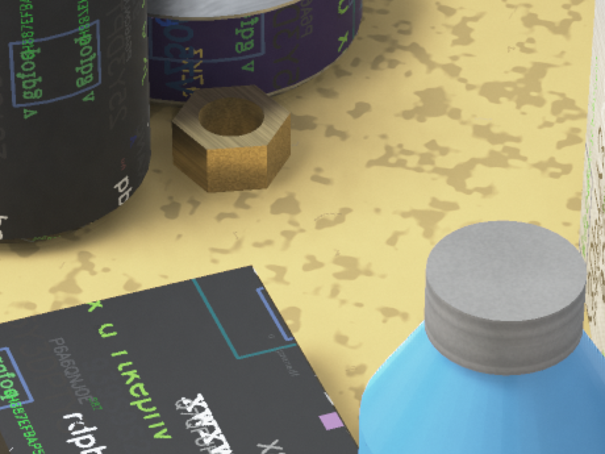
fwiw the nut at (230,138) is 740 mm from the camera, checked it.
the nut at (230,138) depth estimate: 740 mm.
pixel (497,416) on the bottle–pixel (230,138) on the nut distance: 194 mm.
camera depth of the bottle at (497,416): 558 mm.
